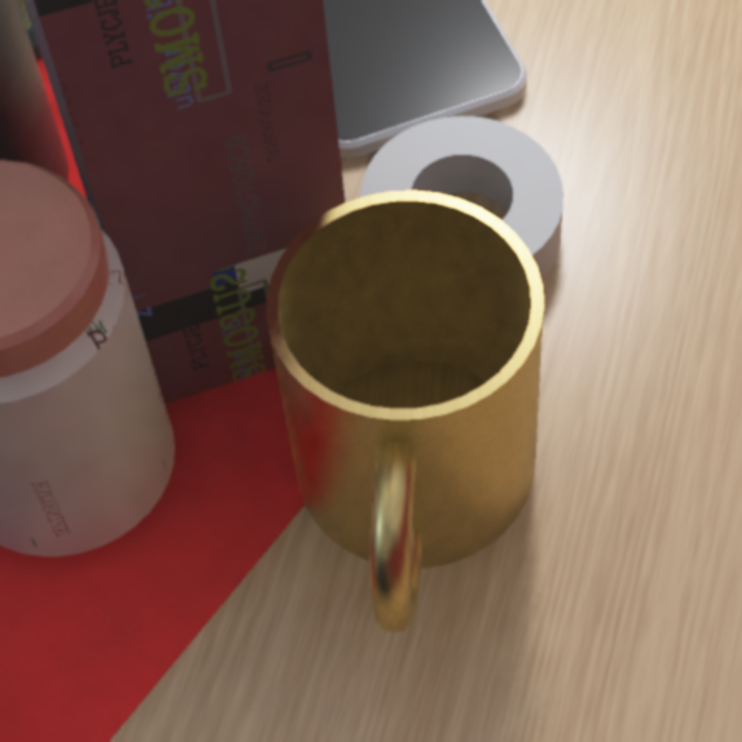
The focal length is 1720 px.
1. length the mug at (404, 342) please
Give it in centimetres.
10.6 cm.
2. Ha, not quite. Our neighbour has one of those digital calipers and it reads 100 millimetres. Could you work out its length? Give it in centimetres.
10 cm.
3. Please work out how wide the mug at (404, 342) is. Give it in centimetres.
6.3 cm.
